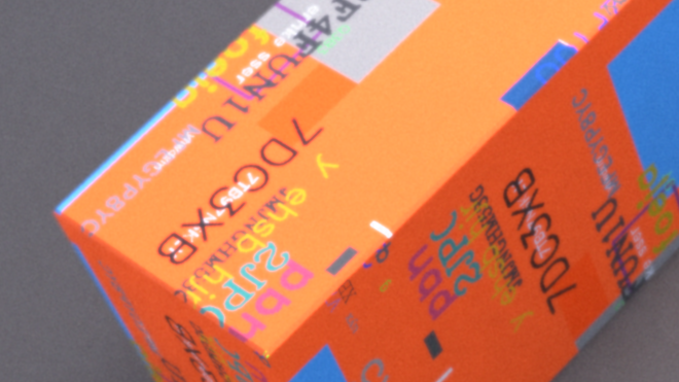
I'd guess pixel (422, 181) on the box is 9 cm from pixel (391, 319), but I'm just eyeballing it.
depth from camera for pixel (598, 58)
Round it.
55 cm

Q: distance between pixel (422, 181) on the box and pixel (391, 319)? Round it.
3 cm

